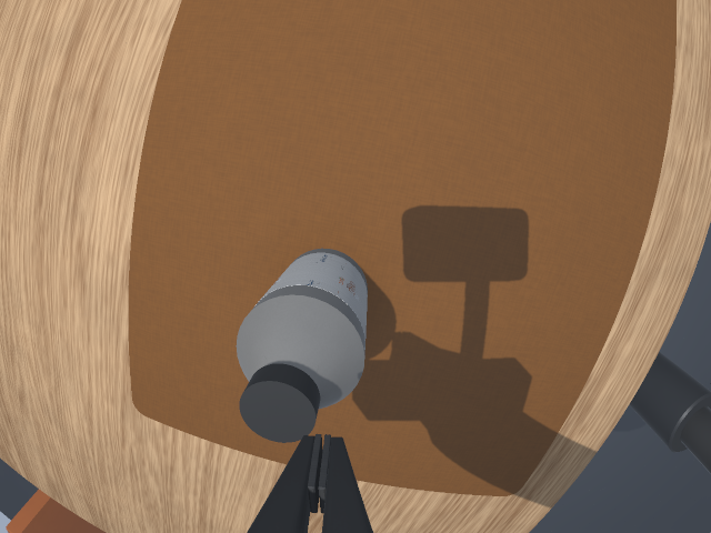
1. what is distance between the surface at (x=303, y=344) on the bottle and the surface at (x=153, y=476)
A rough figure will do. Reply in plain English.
I get 15 inches.
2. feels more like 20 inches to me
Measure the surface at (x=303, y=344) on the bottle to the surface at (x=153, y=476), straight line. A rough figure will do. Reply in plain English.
Roughly 15 inches in a straight line.
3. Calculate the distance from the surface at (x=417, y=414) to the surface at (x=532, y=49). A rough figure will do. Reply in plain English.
That's roughly 12 inches.
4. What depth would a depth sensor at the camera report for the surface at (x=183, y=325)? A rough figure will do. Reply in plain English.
It's 11 inches away.
